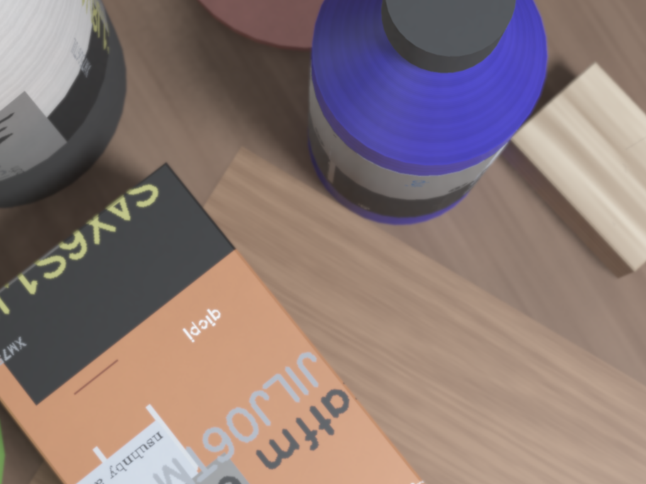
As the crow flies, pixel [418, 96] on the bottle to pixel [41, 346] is 126 millimetres.
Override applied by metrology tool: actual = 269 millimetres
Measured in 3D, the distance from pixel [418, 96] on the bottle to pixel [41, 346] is 269 millimetres.
